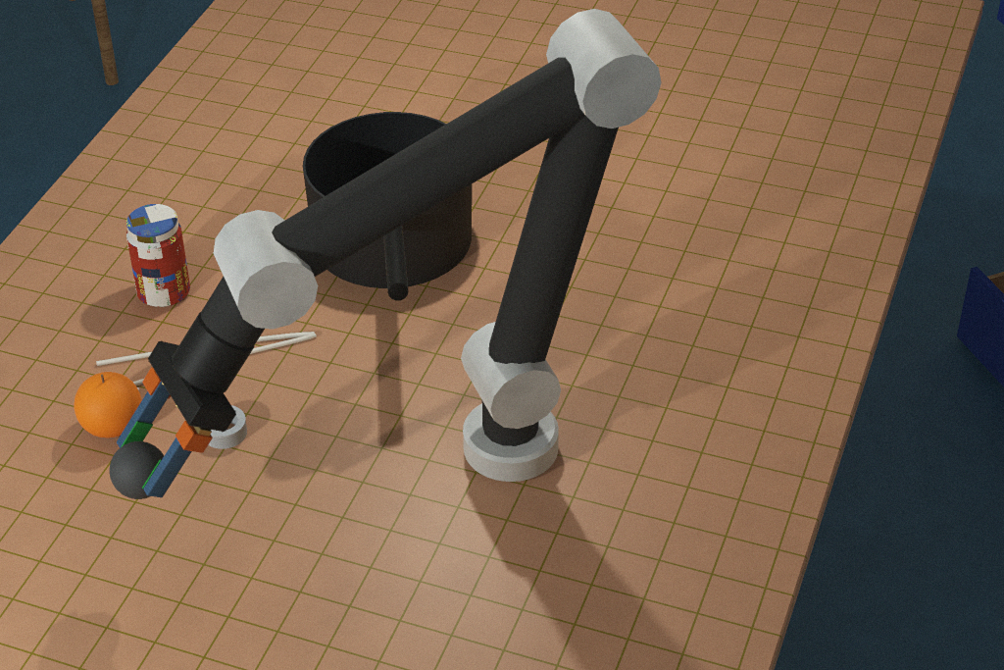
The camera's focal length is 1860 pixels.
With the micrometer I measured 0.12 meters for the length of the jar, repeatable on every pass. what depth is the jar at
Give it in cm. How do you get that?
True size ≈ 12.0 cm (as stated)
Edge pixels: (149, 204), (166, 306)
Size in the image = √((166 - 149)² + (306 - 204)²) = 103 px
Depth = focal length × true size / size in the image = 1860 × 12.0 / 103 = 216.7 cm
